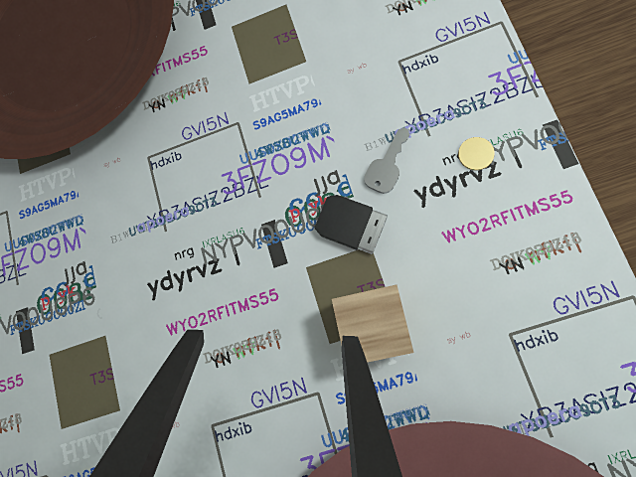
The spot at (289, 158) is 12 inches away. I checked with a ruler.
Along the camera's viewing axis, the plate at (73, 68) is 14 inches out.
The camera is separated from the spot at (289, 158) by 12 inches.
